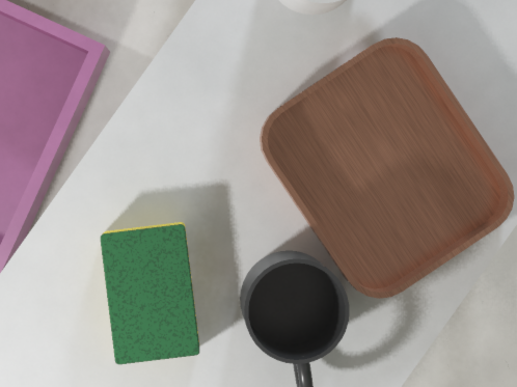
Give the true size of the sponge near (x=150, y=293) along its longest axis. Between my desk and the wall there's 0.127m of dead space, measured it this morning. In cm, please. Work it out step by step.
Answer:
Depth ≈ 111.8 cm
Edge pixels: (142, 227), (158, 359)
Span in pixels = sqrt((158 - 142)^2 + (359 - 227)^2) = 133 px
Focal length ≈ 1500 px
True span = depth * span in pixels / focal length = 111.8 * 133 / 1500 = 9.9 cm
